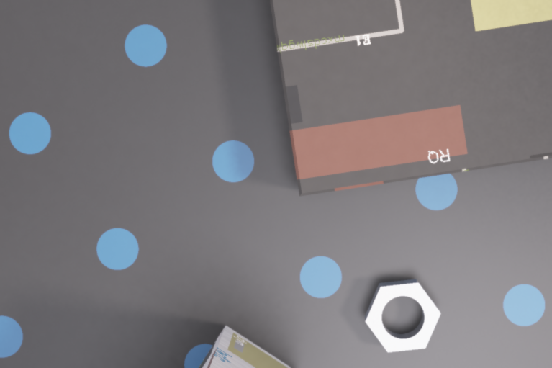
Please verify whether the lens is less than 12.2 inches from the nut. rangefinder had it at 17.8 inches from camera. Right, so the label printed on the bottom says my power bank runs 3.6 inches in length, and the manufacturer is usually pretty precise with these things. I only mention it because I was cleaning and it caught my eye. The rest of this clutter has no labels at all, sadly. no
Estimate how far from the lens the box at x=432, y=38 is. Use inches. 17.2 inches
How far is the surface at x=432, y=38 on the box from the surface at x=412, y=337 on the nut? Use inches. 3.5 inches
